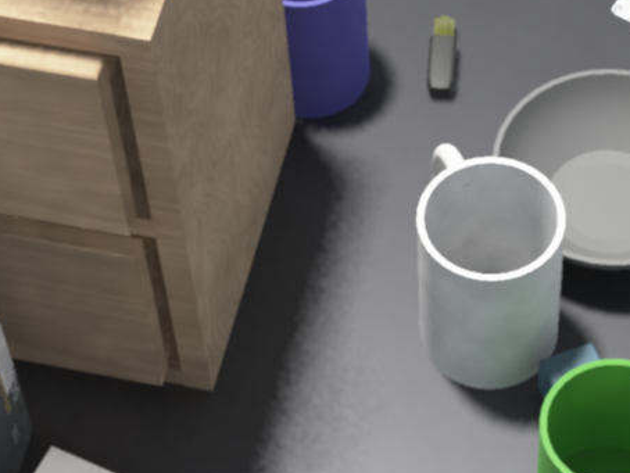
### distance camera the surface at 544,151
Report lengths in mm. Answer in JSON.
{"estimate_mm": 1282}

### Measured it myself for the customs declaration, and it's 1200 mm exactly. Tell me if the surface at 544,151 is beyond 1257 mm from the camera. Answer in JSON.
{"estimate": false}

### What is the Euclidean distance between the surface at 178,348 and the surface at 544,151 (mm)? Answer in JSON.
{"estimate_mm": 225}

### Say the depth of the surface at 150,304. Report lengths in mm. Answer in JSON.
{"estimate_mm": 1079}

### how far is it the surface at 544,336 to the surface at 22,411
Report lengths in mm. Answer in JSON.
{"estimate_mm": 253}

